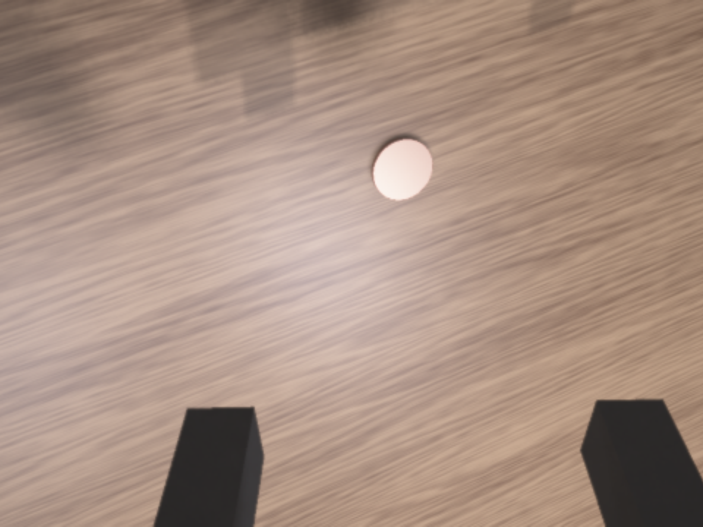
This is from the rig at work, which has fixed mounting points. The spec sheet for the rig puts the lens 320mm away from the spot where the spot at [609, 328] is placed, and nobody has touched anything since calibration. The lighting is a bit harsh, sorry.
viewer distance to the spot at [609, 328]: 320mm
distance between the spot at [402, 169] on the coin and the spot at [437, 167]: 16mm
